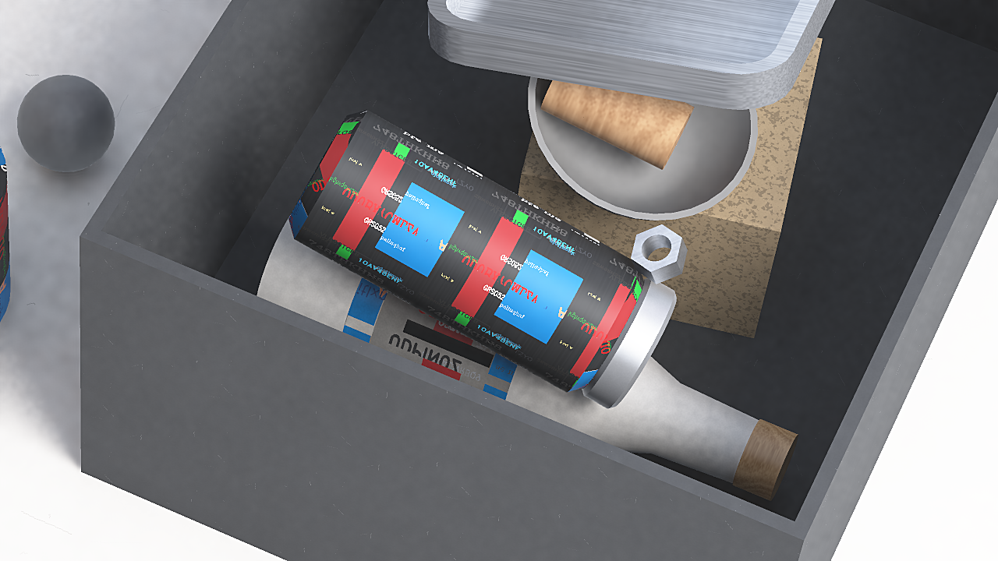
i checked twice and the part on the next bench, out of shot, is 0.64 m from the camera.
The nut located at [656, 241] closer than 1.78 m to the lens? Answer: Yep.
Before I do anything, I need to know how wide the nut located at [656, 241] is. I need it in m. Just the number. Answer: 0.02
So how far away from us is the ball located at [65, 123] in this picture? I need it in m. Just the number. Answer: 1.65
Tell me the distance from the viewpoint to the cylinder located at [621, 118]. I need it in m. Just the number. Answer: 1.56
